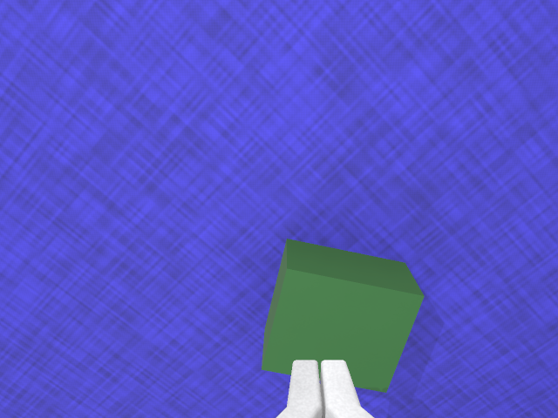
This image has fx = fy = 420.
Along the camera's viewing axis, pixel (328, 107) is 16.9 cm out.
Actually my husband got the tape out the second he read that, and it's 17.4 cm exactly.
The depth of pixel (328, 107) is 17.4 cm.
